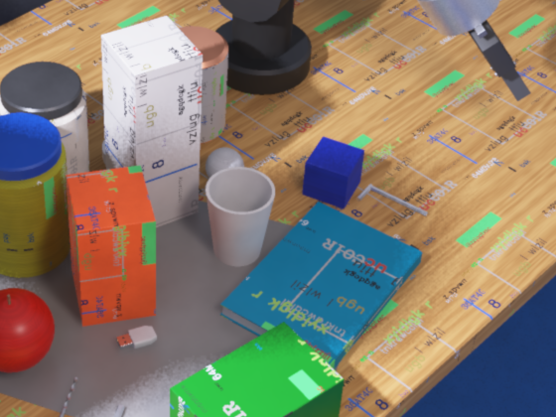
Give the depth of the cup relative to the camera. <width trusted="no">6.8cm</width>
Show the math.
Actual span ≈ 5.5 cm
Edge pixels: (209, 216), (268, 216)
Apparent span = 268 − 209 = 59 px
Focal length ≈ 1250 px
Distance from the camera = focal length × actual span / apparent span = 1250 × 5.5 / 59 = 116.5 cm
